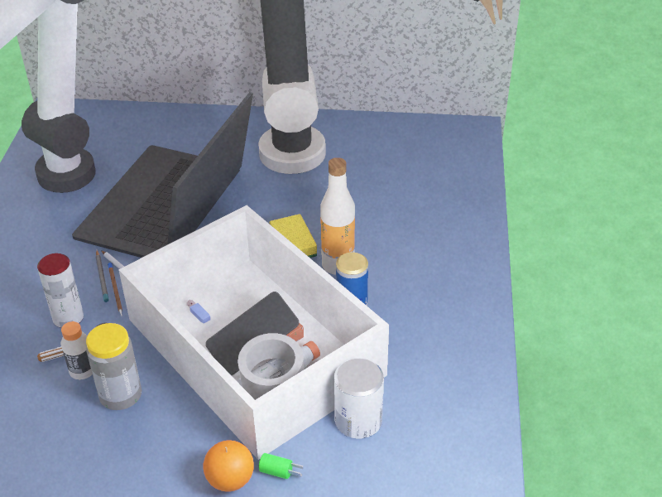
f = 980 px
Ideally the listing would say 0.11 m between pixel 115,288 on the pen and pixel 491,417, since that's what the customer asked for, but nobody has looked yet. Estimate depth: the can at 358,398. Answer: Around 1.43 m
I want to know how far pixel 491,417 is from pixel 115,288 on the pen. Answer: Around 0.7 m
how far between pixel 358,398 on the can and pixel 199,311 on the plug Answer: Around 0.39 m
